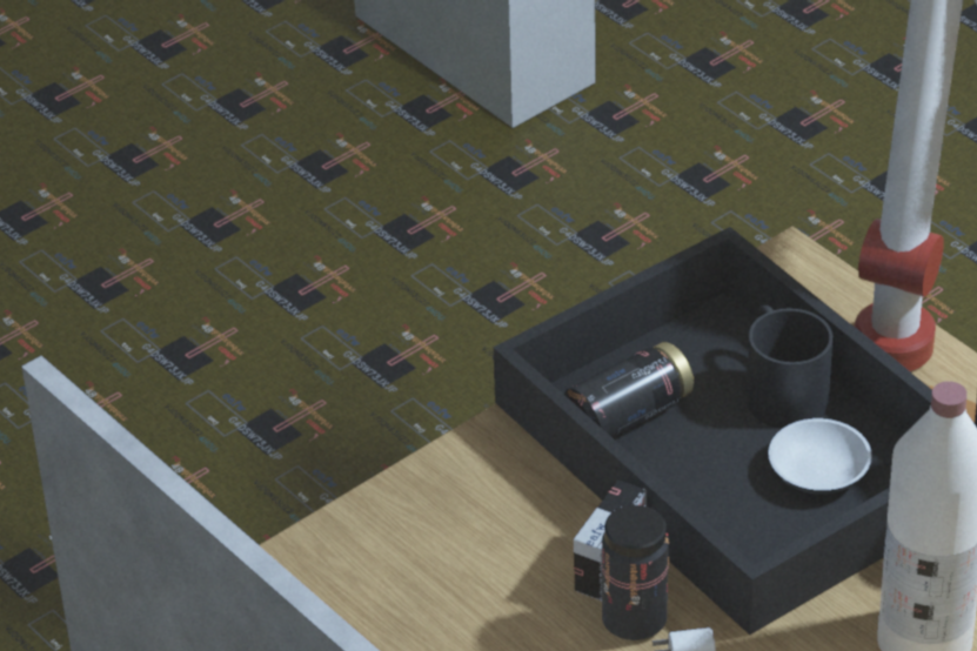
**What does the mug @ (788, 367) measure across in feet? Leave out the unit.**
0.3

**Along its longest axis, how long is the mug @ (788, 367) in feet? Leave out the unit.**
0.4

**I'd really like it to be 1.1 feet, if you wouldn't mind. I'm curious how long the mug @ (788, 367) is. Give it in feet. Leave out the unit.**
0.4

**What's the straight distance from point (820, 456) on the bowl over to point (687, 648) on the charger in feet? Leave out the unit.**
1

